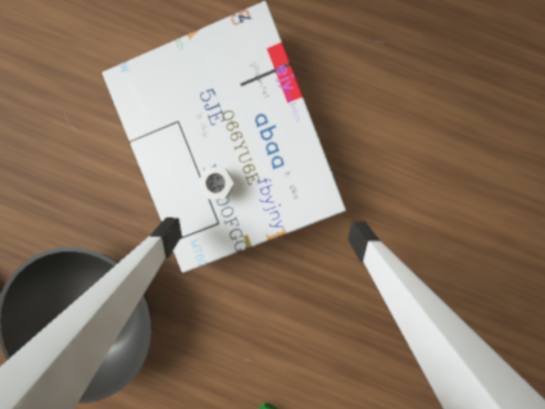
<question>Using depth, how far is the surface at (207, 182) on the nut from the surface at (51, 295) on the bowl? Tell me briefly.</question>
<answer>Roughly 16 centimeters.</answer>
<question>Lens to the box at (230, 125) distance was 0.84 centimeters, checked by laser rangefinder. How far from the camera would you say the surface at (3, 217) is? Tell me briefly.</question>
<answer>19 centimeters or so.</answer>
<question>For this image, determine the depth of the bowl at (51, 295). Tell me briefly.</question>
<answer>18 centimeters from the camera.</answer>
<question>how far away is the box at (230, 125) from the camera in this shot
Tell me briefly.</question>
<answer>Roughly 15 centimeters. The 0.84 centimeters figure must have the wrong number or unit.</answer>
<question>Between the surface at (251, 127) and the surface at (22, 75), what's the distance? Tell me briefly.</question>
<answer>My estimate is 20 centimeters.</answer>
